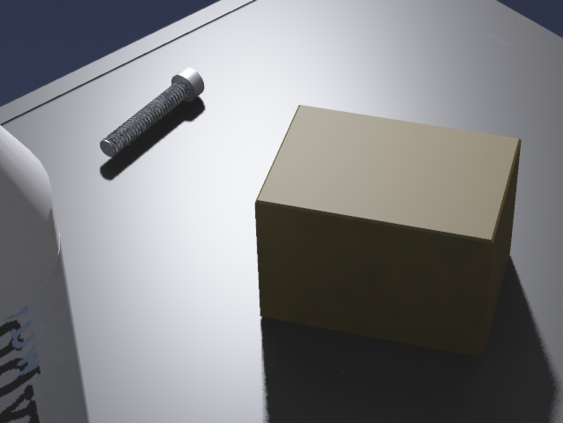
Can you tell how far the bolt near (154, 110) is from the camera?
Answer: around 45.8 centimeters
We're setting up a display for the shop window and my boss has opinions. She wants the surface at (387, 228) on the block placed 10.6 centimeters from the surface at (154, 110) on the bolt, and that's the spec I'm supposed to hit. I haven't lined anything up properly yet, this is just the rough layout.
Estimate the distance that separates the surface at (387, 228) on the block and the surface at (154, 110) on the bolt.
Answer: around 11.4 centimeters
